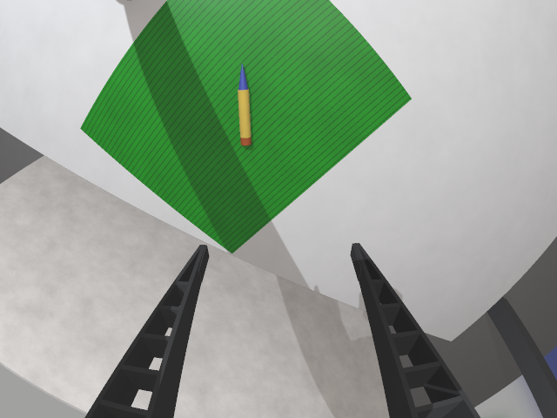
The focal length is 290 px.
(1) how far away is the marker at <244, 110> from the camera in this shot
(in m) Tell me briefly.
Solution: About 0.368 m from the camera.
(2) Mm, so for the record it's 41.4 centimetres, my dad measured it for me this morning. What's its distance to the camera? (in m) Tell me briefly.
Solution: I'll go with the given 0.414 m.
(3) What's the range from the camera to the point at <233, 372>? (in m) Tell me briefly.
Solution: Depth: 0.668 m.
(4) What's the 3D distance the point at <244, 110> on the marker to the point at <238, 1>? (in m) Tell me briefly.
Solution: 0.17 m
